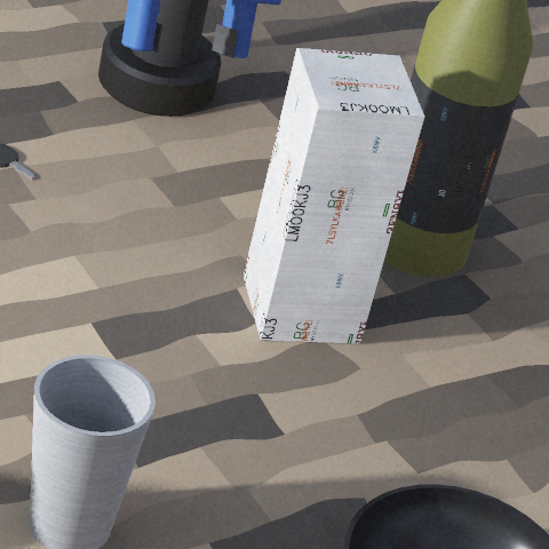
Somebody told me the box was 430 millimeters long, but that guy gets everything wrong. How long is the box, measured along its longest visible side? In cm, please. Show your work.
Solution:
Distance from the camera: about 141.8 cm
Endpoints: (299, 341), (367, 53)
Span in the image = sqrt((367 - 299)^2 + (341 - 53)^2) = 296 px
Focal length: about 2110 px
True span = distance from the camera * span in the image / focal length = 141.8 * 296 / 2110 = 19.9 cm
